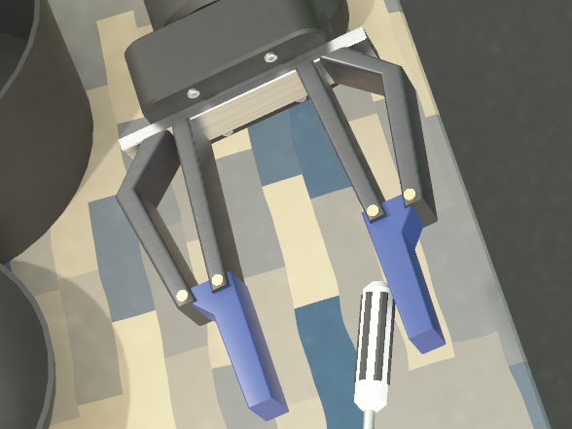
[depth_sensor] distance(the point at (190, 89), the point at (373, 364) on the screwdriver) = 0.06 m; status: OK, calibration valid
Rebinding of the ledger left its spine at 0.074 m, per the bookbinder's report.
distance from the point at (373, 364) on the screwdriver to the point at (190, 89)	0.06 m
